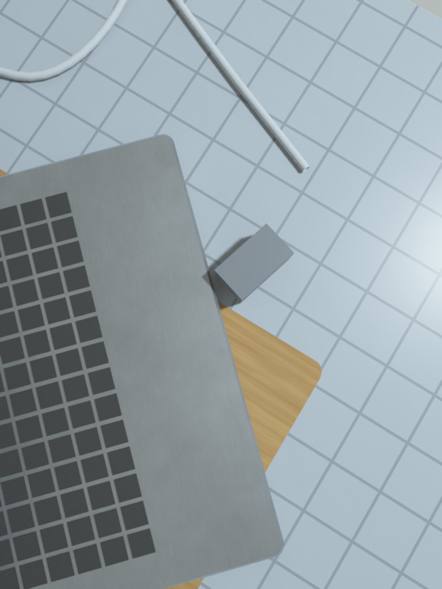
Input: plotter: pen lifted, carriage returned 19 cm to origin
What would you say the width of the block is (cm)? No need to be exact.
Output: Looks like 3 cm.
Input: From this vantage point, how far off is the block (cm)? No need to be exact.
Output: Approximately 34 cm.
